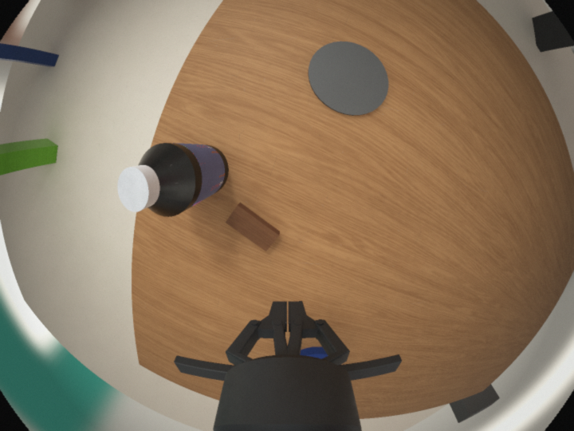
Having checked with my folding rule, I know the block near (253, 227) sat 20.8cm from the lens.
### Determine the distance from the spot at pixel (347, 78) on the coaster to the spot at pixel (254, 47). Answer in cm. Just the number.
10.1

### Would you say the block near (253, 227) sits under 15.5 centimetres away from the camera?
no

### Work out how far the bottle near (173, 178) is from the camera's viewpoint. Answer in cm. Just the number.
11.5

